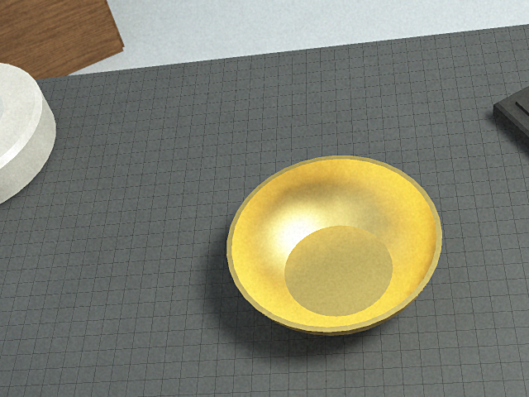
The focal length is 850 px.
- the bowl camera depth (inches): 20.2
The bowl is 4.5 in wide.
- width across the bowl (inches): 4.5
